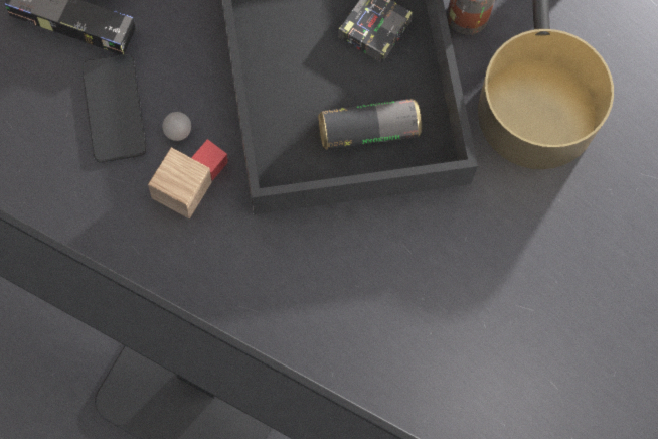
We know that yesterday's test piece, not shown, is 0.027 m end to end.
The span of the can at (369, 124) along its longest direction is 0.13 m.
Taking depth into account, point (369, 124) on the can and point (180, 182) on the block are 0.27 m apart.
